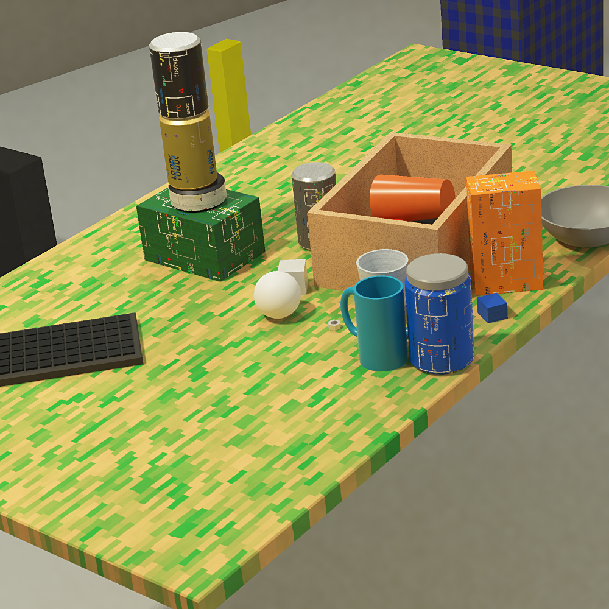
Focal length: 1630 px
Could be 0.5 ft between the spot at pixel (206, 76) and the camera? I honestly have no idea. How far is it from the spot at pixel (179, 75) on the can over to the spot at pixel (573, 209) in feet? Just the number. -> 2.1
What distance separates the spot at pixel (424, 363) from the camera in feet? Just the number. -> 7
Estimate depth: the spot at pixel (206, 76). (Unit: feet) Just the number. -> 18.2
